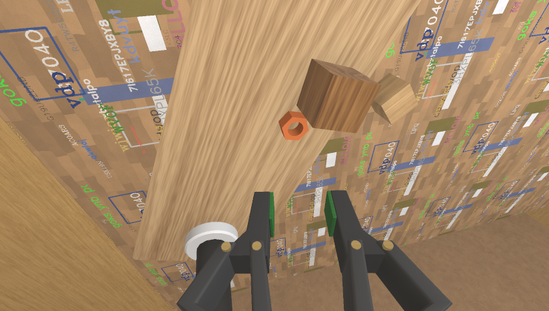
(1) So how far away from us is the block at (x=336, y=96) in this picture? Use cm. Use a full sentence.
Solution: The depth at the block at (x=336, y=96) is 22.6 cm.
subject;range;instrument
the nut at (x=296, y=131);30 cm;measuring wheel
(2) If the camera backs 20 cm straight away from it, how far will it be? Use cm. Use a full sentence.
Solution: That would be 50 cm.
